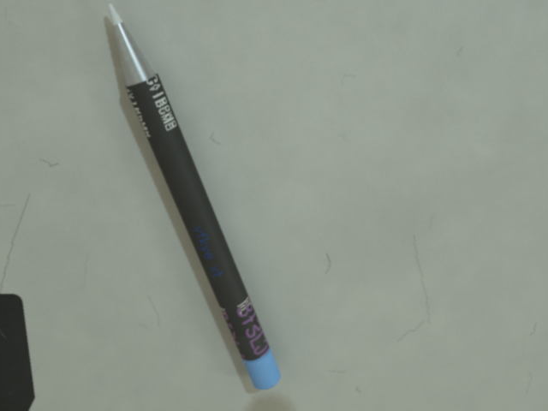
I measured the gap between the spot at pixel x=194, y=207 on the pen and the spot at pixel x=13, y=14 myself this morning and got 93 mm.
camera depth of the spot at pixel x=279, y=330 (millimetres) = 273
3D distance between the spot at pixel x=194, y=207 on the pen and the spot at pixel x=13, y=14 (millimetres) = 93
